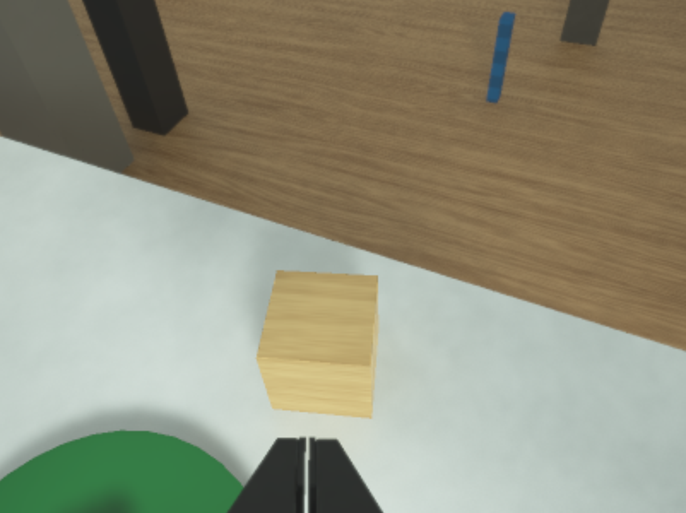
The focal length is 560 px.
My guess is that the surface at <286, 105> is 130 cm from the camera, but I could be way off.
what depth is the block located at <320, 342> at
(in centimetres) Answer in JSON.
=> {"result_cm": 26.2}
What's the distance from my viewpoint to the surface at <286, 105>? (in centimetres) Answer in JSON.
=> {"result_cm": 200.9}
